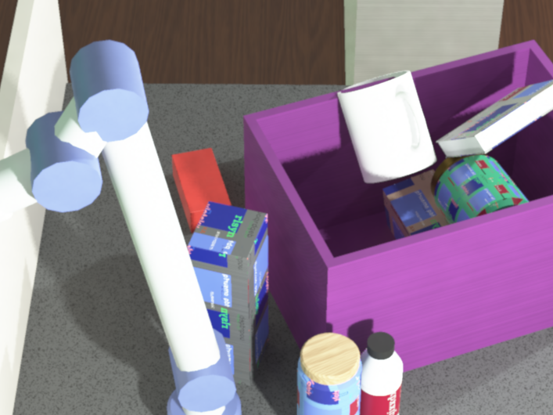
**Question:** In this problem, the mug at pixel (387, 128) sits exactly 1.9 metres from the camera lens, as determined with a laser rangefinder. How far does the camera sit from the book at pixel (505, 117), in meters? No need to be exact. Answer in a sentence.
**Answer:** The depth is 1.8 metres.

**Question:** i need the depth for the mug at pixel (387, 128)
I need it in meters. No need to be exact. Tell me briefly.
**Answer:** From what you told me, 1.9 metres.

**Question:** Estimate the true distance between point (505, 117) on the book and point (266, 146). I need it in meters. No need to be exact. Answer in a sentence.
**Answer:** I get 0.3 metres.

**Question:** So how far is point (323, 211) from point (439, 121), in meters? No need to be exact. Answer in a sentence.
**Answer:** It comes to 0.2 metres.

